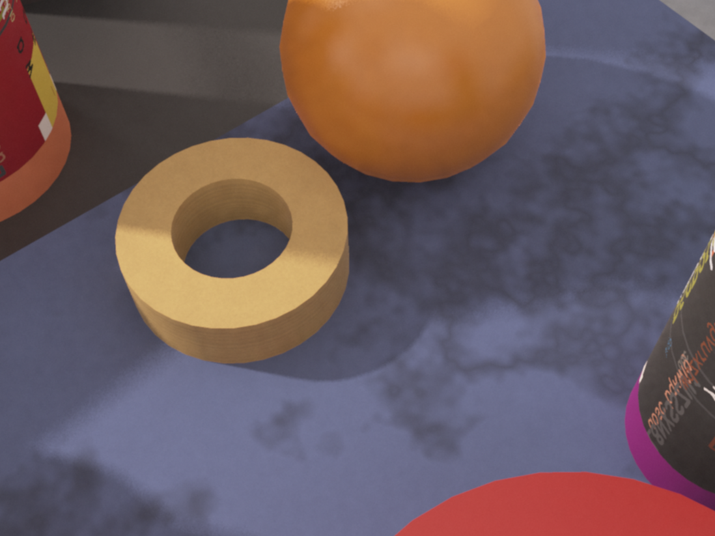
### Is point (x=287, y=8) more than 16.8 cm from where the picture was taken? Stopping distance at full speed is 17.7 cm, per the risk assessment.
yes

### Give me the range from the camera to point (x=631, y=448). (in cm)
23.5 cm

